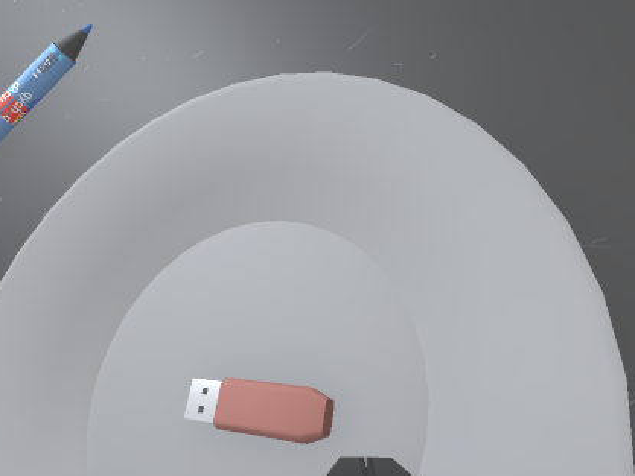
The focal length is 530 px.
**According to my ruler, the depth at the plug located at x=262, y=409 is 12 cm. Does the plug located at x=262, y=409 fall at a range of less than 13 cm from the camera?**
yep

